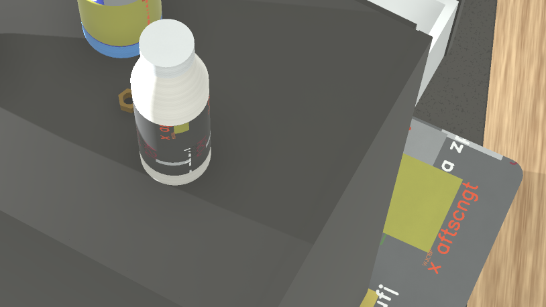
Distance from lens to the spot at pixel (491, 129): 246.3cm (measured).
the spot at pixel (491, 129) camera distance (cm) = 246.3
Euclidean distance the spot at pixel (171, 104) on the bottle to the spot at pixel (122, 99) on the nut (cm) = 13.3
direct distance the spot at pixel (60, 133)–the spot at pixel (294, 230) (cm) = 18
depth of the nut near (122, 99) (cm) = 103.2
